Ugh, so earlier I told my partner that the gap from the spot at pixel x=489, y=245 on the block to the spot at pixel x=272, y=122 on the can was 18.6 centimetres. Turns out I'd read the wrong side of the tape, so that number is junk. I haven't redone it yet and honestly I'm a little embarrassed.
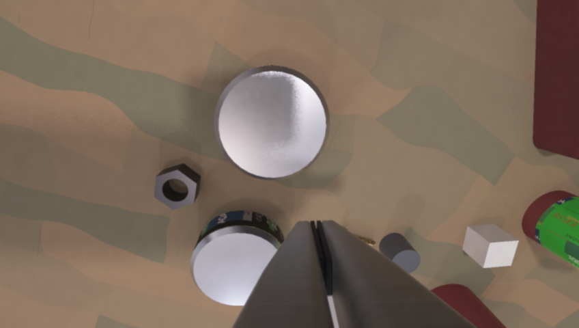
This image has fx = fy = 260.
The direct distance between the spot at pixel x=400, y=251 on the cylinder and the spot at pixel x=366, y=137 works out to 11.2 centimetres.
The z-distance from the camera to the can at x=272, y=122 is 18.9 centimetres.
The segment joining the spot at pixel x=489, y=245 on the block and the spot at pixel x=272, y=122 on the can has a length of 23.8 centimetres.
